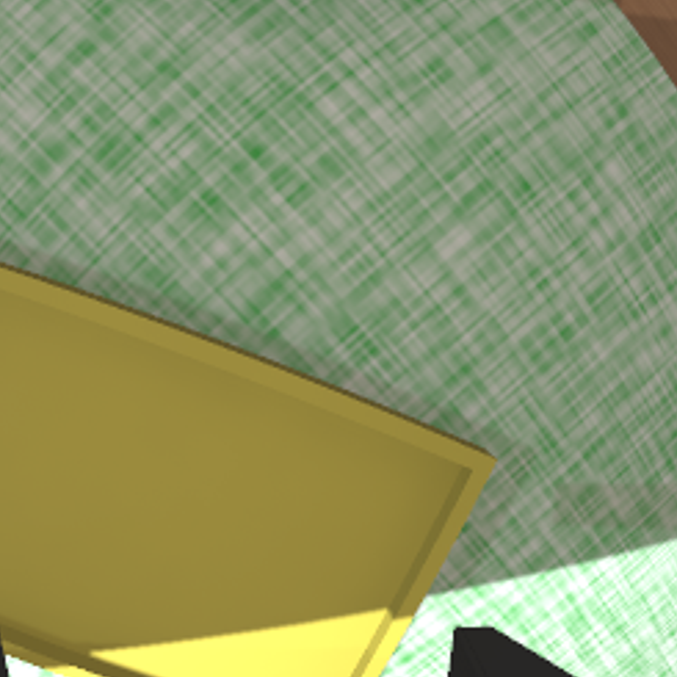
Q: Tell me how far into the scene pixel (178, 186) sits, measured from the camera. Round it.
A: around 7 inches
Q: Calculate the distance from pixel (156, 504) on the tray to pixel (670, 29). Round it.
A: around 41 inches
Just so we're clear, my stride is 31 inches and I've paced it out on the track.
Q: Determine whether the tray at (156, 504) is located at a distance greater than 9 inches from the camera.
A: no
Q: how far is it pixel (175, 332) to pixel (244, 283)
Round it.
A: around 1 inch
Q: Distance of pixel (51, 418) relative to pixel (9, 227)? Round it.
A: around 2 inches
